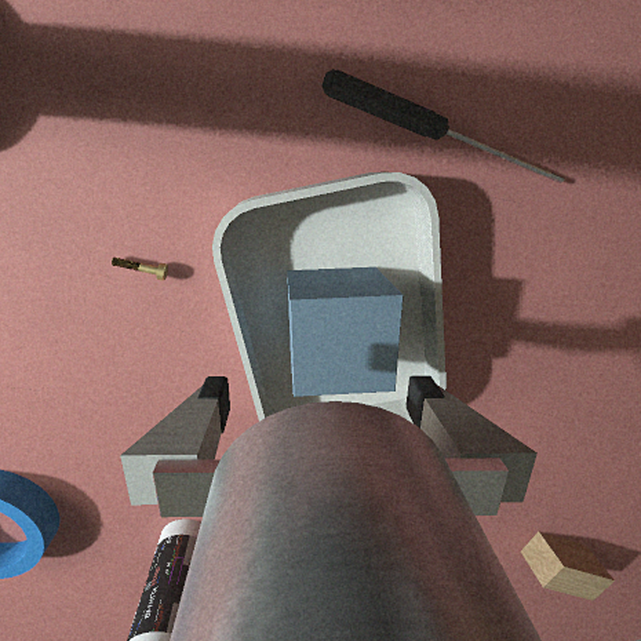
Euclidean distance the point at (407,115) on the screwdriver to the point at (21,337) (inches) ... 12
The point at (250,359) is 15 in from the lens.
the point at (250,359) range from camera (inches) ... 15
